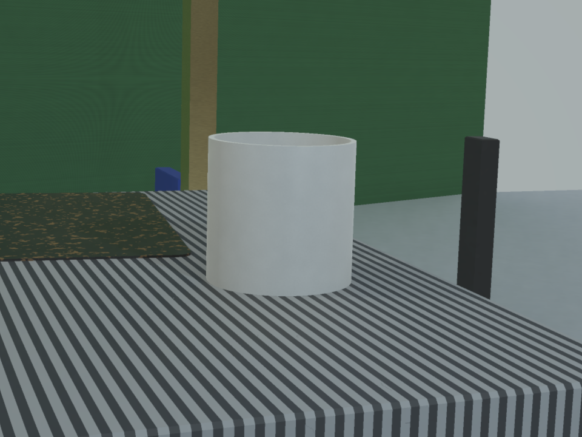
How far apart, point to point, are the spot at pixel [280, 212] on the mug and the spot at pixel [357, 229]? 4.21 meters
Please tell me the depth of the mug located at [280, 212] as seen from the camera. 0.57 meters
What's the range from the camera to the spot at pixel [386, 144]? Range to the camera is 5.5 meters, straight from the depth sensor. 5.5 meters
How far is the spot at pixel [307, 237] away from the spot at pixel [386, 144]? 4.96 meters
